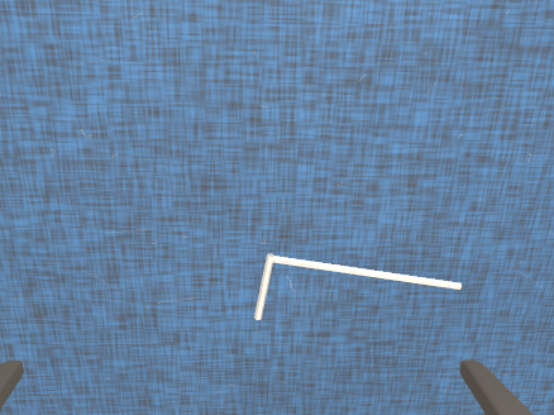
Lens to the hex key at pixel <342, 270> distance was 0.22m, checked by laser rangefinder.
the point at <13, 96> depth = 0.19m
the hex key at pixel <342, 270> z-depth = 0.22m
